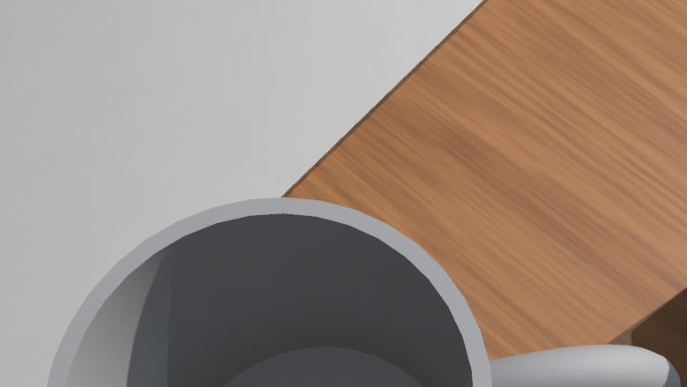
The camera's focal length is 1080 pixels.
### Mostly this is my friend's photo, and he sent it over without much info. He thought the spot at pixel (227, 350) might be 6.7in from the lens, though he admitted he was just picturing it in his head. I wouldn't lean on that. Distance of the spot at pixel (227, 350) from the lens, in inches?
9in

